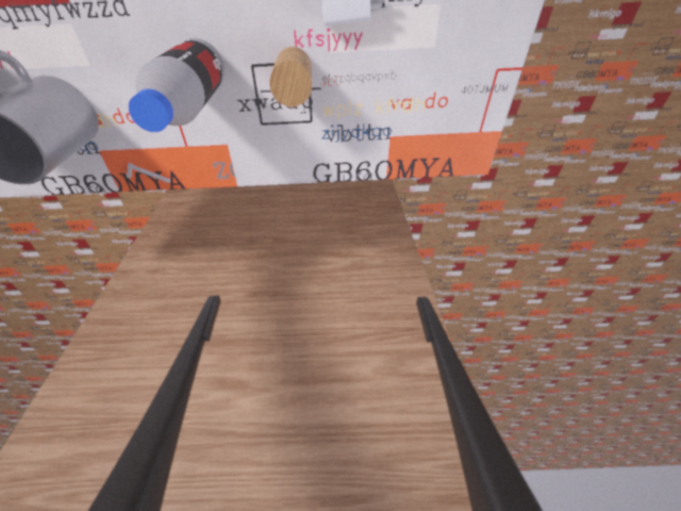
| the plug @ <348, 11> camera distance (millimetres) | 326 |
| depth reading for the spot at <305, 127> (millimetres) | 425 |
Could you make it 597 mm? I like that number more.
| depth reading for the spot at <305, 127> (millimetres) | 425 |
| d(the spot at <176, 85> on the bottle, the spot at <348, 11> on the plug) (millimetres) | 186 |
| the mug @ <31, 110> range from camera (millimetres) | 311 |
